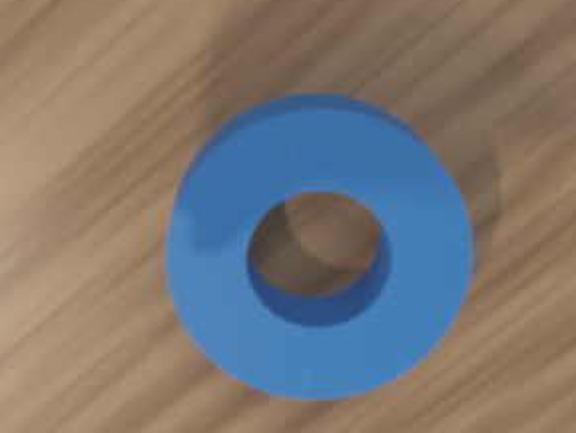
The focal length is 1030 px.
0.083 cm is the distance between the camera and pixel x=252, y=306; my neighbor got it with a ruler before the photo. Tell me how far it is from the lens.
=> About 23 cm, going by the photo. Is 0.083 cm a typo?
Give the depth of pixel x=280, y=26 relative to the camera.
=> about 23.1 cm
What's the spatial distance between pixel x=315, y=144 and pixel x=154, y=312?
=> about 6.2 cm
